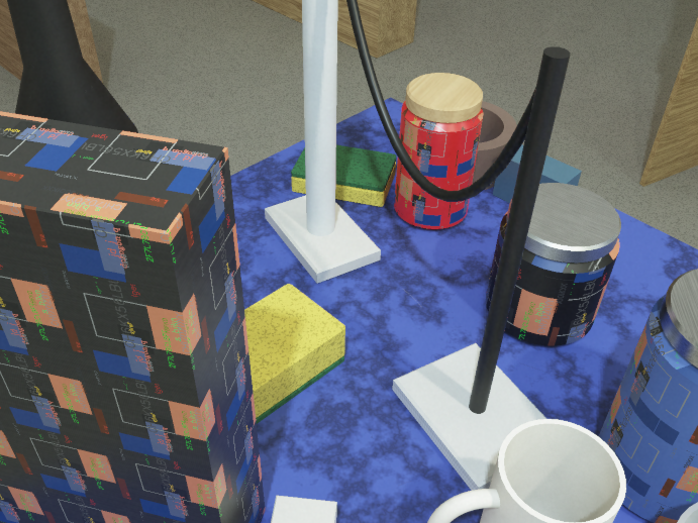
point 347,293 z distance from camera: 0.62 m.
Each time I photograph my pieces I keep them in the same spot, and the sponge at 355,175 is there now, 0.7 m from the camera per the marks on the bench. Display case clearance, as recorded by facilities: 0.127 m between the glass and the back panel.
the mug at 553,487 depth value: 0.439 m.
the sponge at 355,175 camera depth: 0.7 m.
